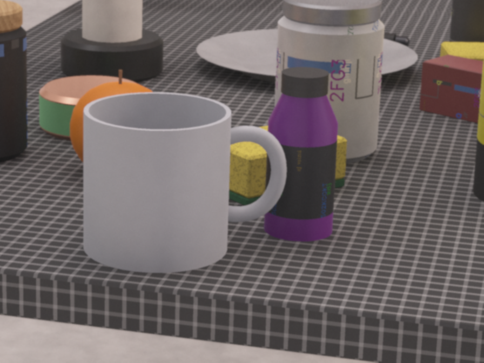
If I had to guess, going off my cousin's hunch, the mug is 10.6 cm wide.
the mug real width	12.7 cm
